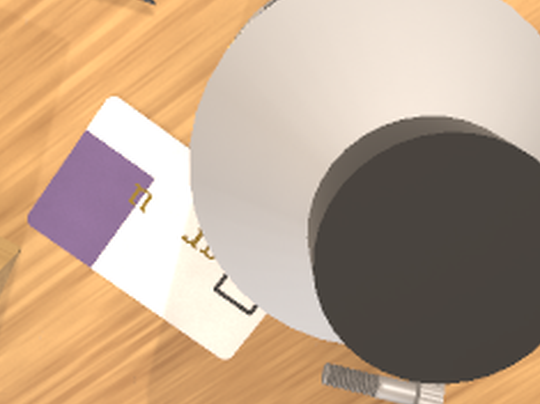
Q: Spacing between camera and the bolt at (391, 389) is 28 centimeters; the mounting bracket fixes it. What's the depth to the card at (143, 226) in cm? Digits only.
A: 27.9
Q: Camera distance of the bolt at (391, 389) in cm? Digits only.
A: 28
